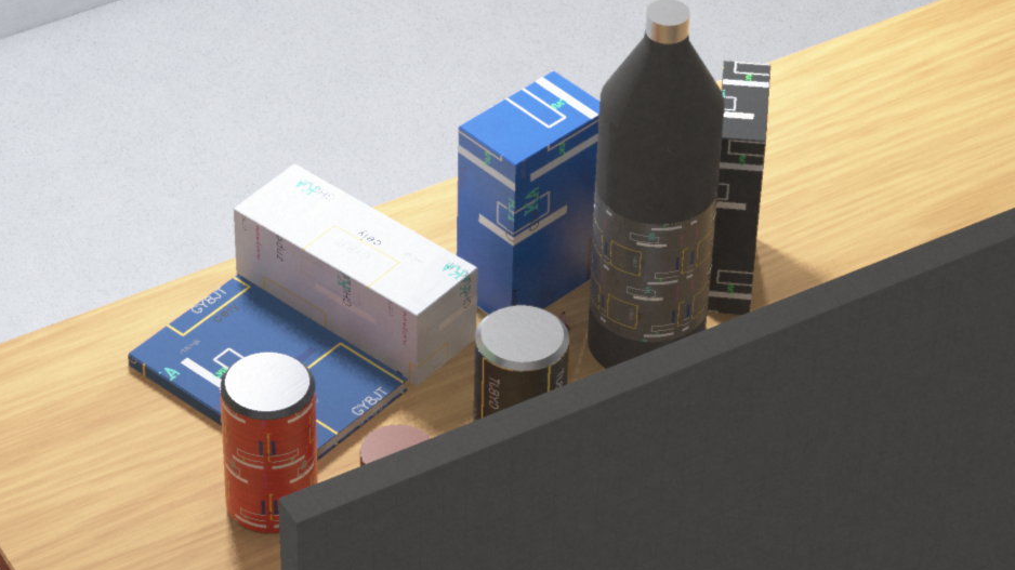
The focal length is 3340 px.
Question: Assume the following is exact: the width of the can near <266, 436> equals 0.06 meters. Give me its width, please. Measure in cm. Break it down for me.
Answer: Physical size: about 6.0 cm (from the question)
There's nothing to calculate: the width is 6.0 cm.
